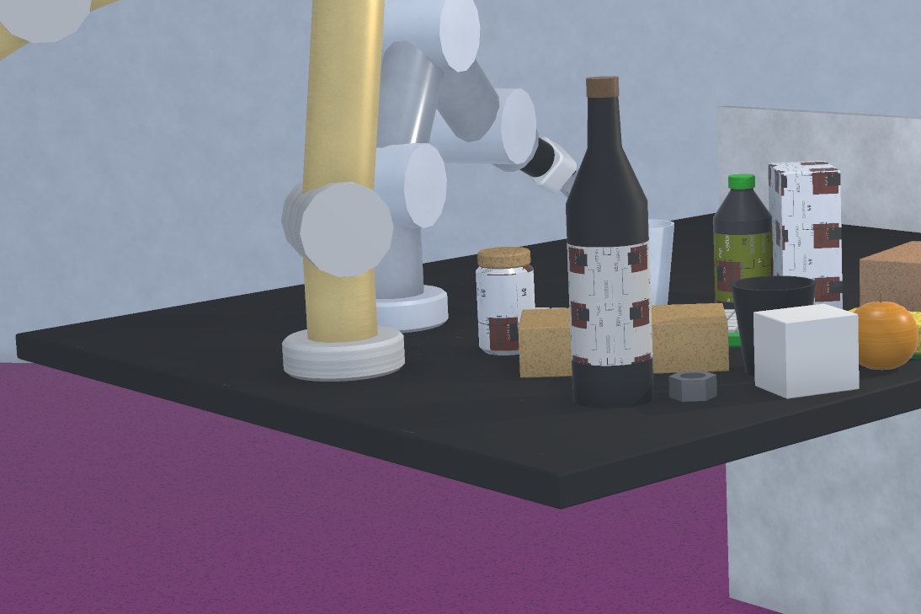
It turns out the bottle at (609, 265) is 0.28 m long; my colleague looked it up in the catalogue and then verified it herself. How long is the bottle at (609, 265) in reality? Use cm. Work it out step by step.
Physical size = 28.0 cm (from the question)
So the length is 28.0 cm.
